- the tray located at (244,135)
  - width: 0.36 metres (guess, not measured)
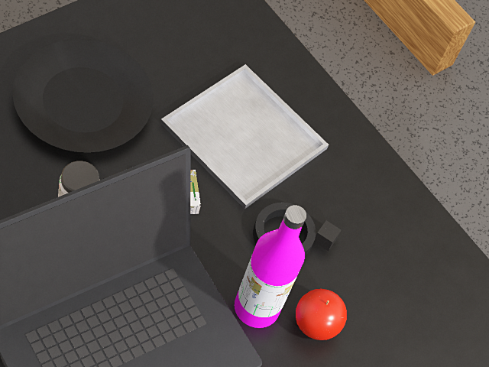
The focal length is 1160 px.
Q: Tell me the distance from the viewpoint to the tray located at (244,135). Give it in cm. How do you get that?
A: Actual size ≈ 22.4 cm
Edge pixels: (203, 91), (287, 177)
Size in the image = √((287 − 203)² + (177 − 91)²) = 120 px
Depth = focal length × actual size / size in the image = 1160 × 22.4 / 120 = 216.5 cm
